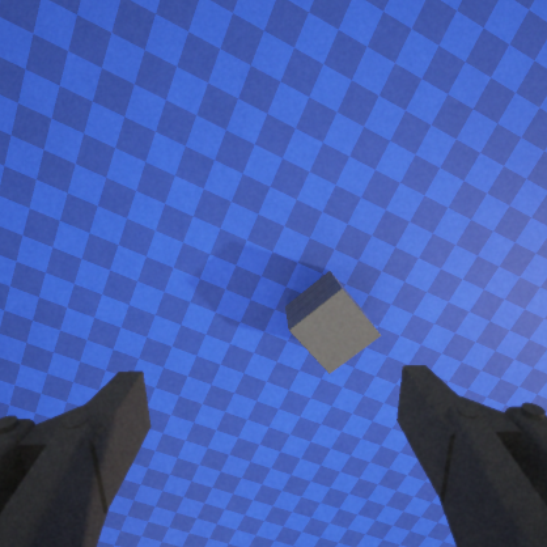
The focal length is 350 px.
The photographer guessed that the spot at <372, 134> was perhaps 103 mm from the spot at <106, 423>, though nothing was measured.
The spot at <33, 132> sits 209 mm from the camera.
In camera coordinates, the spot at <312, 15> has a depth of 195 mm.
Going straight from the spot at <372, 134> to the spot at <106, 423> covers 203 mm.
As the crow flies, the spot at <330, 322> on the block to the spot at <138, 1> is 202 mm.
